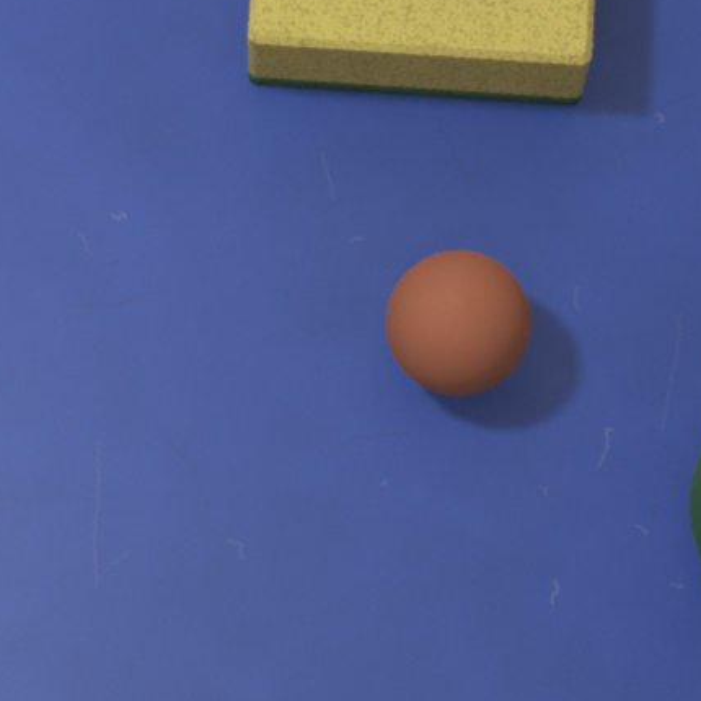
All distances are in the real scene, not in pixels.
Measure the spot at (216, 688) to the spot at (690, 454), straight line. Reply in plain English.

Looks like 15.8 centimetres.

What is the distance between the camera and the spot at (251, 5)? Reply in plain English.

It's about 97.5 centimetres away.

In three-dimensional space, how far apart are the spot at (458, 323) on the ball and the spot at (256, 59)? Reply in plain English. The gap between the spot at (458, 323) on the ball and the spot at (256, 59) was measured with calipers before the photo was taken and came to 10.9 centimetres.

10.9 centimetres

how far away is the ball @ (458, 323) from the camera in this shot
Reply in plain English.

That's 93.5 centimetres.

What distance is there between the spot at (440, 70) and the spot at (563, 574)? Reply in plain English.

It comes to 15.5 centimetres.

